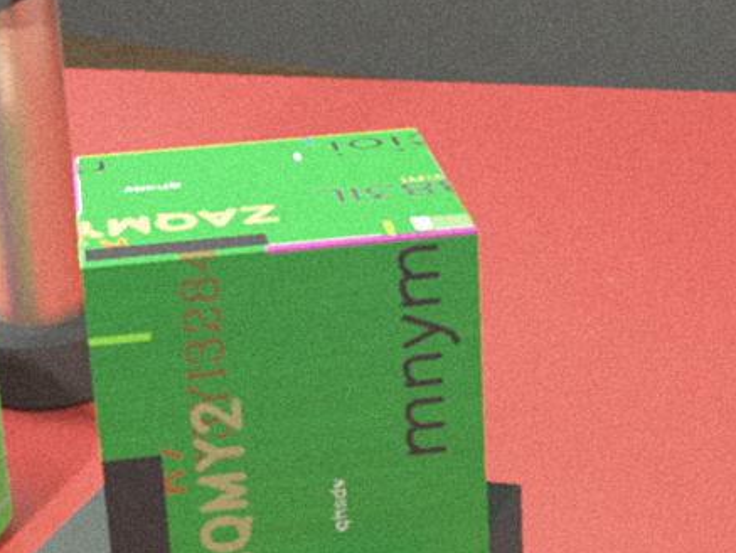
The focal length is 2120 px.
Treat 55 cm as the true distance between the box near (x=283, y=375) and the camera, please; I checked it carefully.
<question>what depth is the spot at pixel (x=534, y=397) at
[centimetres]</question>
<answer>116.2</answer>
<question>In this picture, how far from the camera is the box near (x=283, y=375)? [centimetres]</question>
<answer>55</answer>
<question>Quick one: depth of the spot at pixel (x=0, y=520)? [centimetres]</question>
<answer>102.5</answer>
